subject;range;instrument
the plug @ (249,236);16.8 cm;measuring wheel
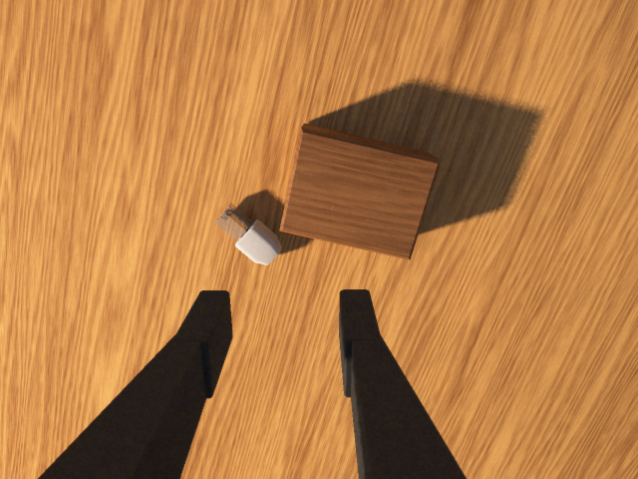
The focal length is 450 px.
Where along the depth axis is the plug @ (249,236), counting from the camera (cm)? 16.8
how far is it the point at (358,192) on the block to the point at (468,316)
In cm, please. 8
